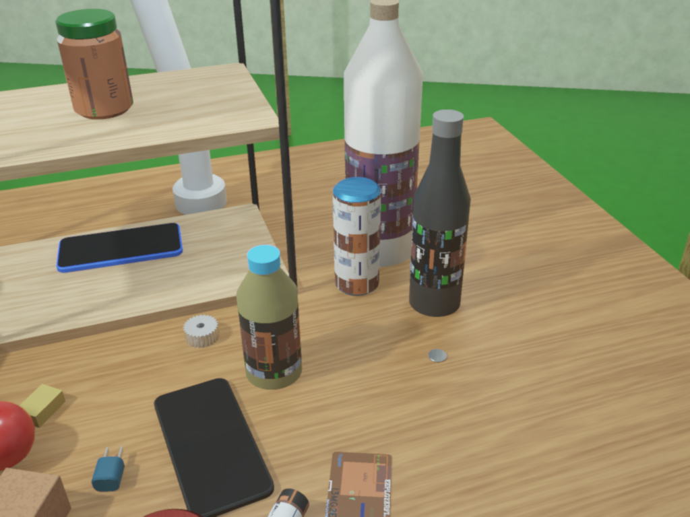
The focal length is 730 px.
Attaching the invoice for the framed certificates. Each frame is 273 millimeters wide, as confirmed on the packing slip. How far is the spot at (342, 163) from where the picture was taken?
1141 millimeters

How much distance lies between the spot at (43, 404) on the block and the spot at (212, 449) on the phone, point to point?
177 millimeters

